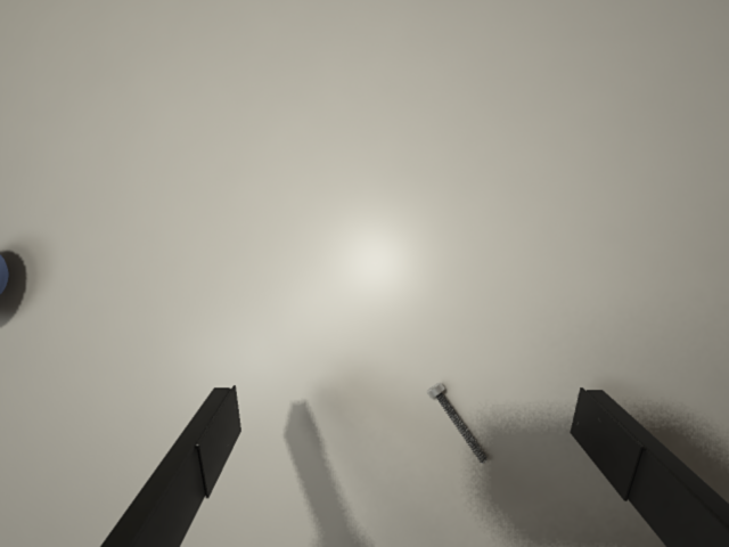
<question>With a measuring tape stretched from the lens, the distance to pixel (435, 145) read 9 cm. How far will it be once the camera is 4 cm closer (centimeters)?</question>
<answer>5</answer>
